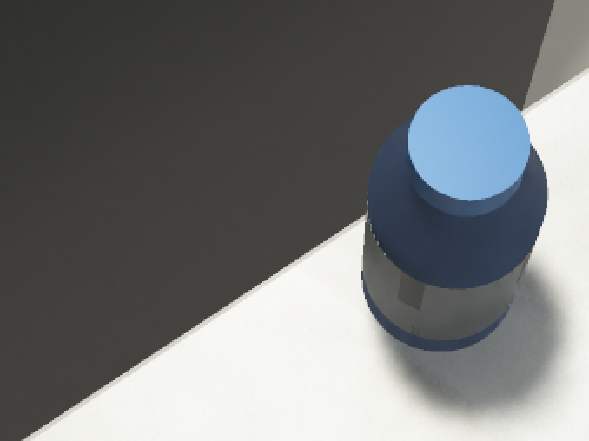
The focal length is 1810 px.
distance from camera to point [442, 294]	48.9 centimetres
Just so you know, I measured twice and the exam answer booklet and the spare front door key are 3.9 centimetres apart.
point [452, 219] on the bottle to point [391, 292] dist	6.1 centimetres
